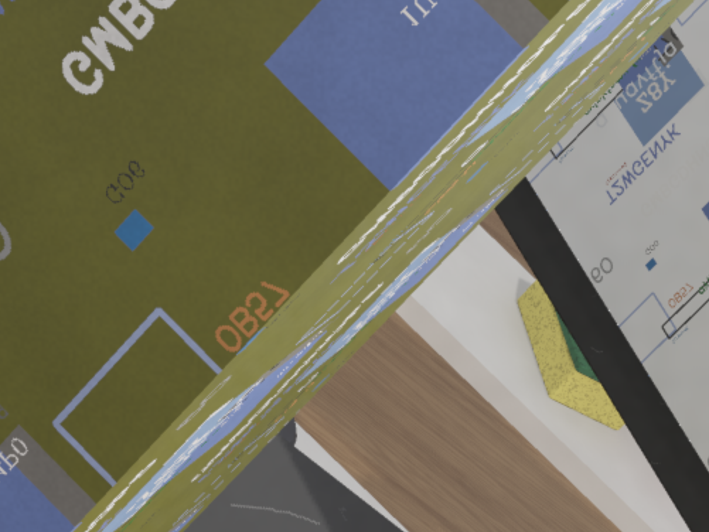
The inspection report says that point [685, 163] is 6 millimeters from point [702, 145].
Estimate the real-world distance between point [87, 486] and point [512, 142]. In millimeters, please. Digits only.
117
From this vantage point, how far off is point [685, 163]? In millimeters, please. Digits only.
758
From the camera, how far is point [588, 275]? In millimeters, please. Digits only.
772
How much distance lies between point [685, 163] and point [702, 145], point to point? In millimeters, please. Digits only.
6
